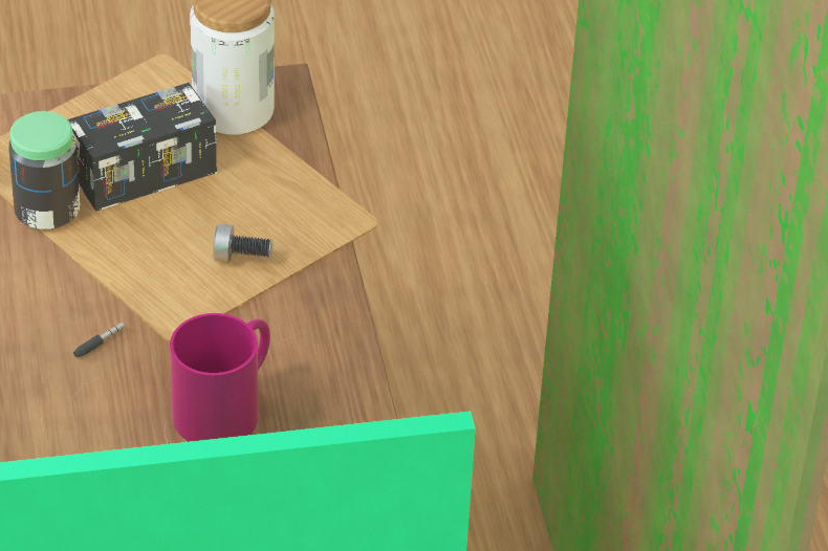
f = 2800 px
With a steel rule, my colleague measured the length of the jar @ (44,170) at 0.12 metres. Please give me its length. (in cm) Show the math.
Physical size = 12.0 cm, as given
There's nothing to calculate: the length is 12.0 cm.
